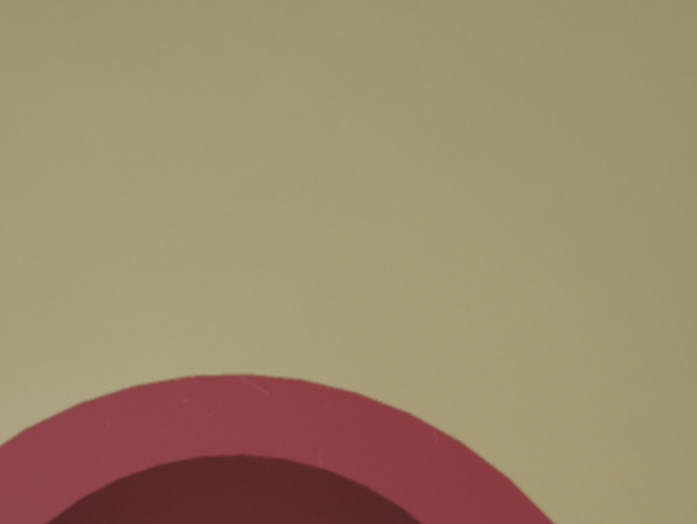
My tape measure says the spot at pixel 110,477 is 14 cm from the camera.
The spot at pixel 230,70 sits 27 cm from the camera.
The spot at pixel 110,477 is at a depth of 14 cm.
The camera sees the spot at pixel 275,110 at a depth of 25.8 cm.
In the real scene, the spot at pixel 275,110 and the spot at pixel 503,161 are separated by 6.3 cm, point to point.
